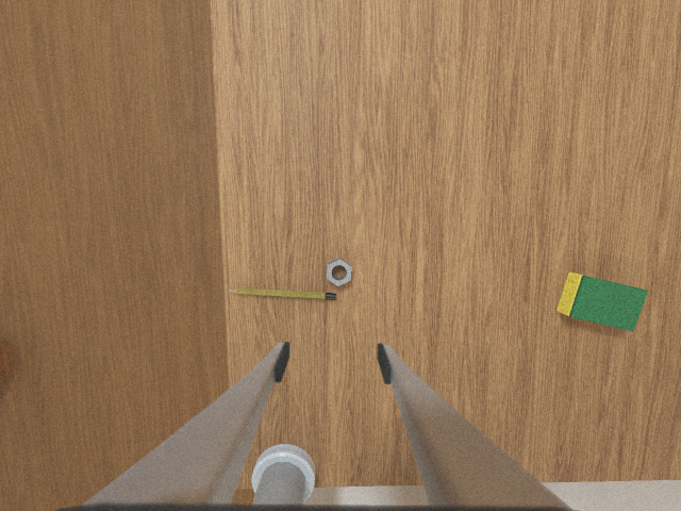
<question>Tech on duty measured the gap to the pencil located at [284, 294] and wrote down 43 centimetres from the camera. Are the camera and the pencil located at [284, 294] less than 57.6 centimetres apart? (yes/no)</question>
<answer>yes</answer>
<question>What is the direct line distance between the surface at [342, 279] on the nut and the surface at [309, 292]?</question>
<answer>5 centimetres</answer>
